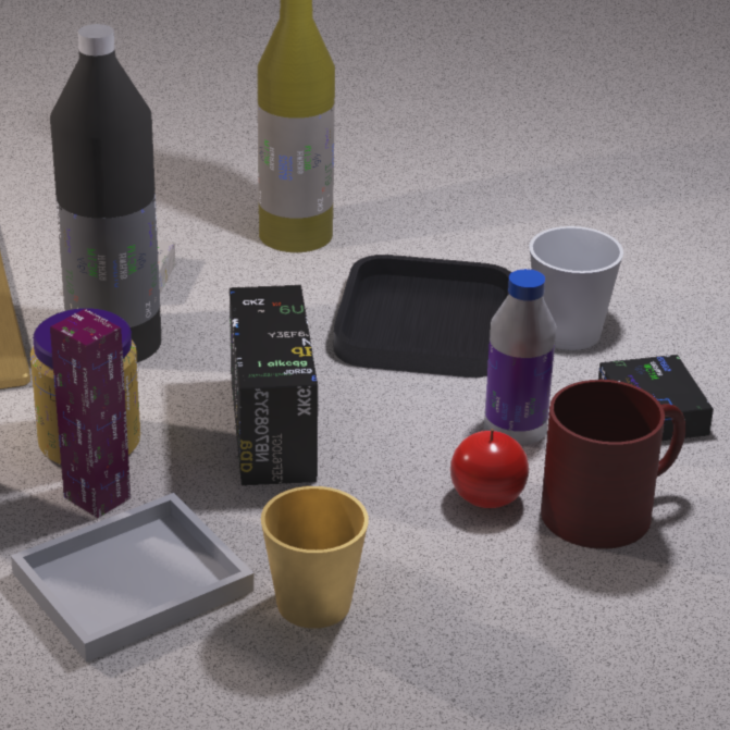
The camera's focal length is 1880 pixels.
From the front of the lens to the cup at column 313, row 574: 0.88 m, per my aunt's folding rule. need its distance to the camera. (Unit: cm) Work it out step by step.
Distance = 88.0 cm (given)
There's nothing to calculate: the depth is 88.0 cm.
